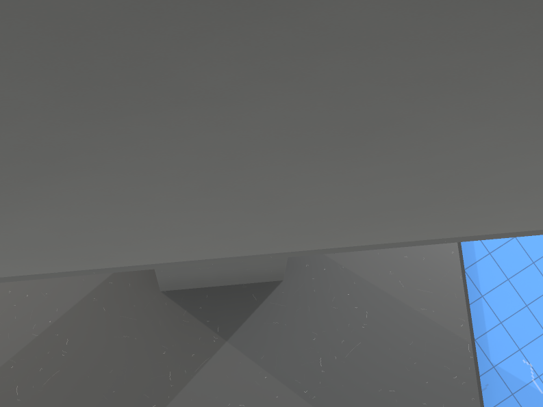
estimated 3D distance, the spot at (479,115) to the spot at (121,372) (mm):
268
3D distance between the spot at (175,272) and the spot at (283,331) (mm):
62
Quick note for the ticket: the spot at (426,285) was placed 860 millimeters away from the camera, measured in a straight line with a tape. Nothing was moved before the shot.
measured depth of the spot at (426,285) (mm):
860
